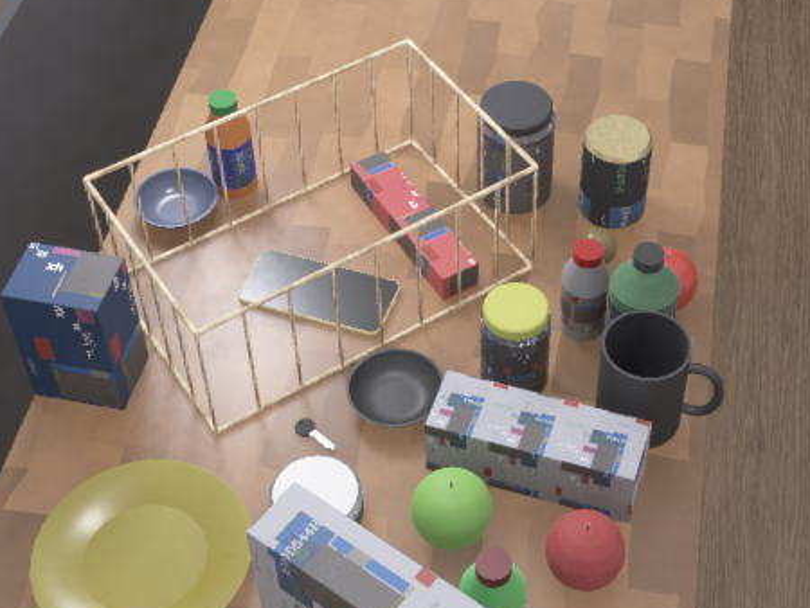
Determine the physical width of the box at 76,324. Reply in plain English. Measured across, the box at 76,324 comes to 14 cm.
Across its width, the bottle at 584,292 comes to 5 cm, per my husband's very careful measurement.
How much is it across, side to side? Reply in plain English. The bottle at 584,292 measures 5 cm across.
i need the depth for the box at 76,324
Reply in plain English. The camera is separated from the box at 76,324 by 148 cm.
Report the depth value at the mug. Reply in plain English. The mug sits 158 cm from the camera.
